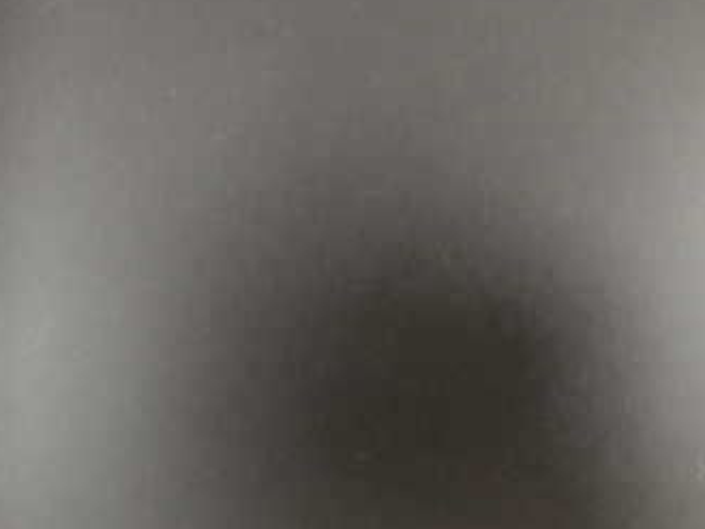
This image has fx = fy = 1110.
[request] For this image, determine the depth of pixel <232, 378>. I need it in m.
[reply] 0.139 m
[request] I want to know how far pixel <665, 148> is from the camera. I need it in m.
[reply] 0.134 m
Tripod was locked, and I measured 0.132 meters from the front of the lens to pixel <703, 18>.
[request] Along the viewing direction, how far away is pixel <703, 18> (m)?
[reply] 0.132 m
